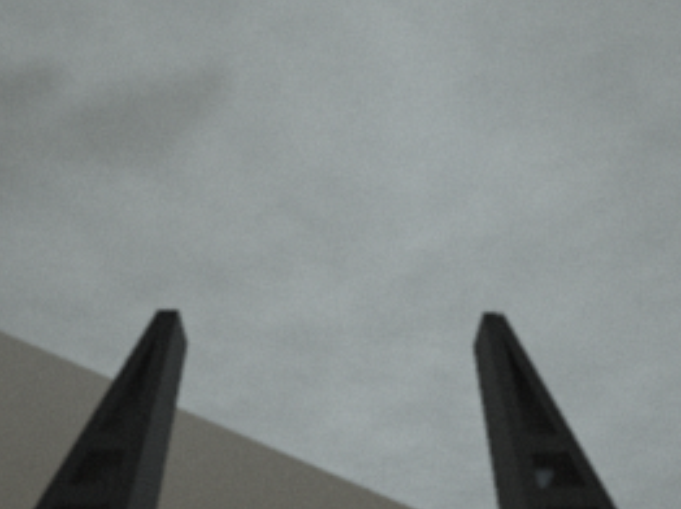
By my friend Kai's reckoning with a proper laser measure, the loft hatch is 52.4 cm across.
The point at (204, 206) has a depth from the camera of 33.8 cm.
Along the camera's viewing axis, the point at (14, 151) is 30.5 cm out.
